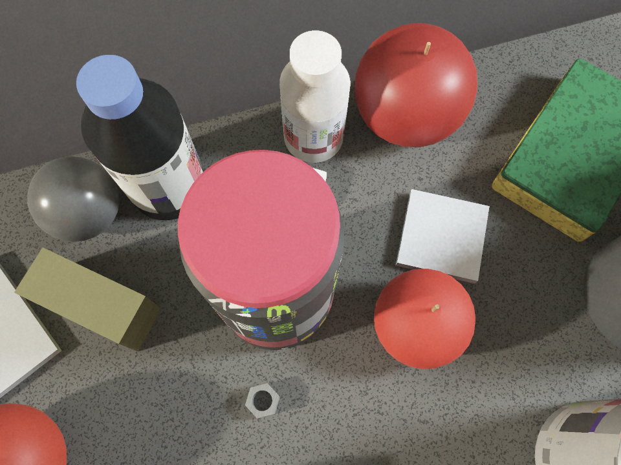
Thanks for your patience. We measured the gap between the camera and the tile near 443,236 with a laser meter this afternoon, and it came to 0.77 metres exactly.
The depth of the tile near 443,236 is 0.77 metres.
